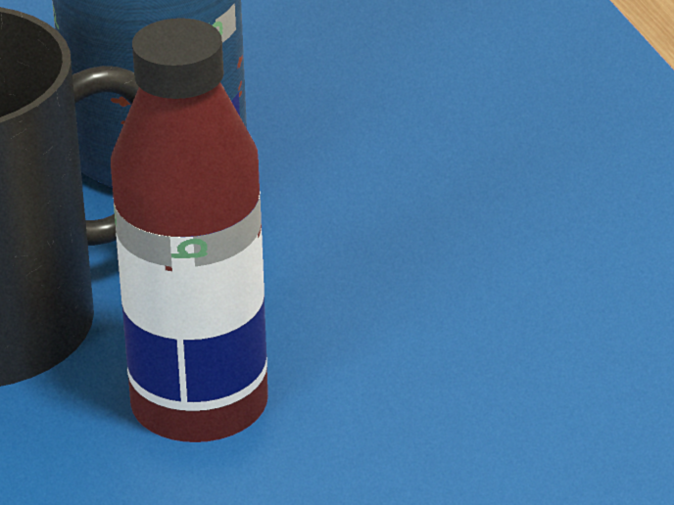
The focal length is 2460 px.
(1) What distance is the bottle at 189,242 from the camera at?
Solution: 835 mm
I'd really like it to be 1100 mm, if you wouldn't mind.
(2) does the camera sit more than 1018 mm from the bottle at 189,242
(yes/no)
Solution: no
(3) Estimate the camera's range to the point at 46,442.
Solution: 890 mm
